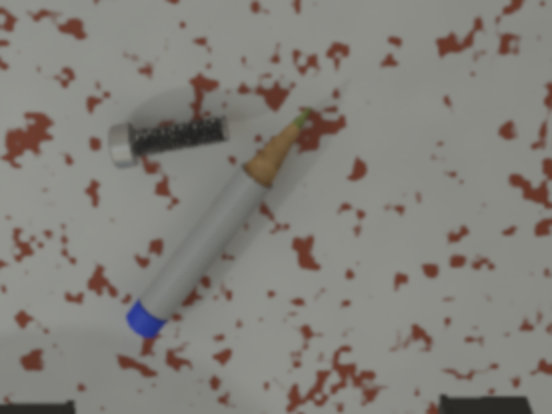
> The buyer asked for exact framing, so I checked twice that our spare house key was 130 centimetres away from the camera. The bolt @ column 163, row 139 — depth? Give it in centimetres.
29.6
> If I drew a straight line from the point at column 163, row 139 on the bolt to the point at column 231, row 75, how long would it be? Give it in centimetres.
2.6
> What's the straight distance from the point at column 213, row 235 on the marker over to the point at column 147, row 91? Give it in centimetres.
4.4
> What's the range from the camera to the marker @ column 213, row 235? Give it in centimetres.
30.4
